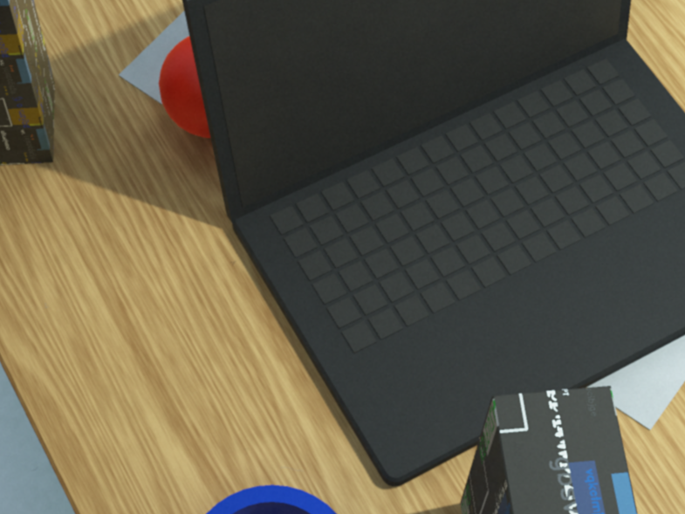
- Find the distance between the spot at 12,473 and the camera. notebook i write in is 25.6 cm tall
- 170.9 cm
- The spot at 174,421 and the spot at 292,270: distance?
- 12.2 cm
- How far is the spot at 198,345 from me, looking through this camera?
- 90.8 cm
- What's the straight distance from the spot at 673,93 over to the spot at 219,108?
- 33.7 cm
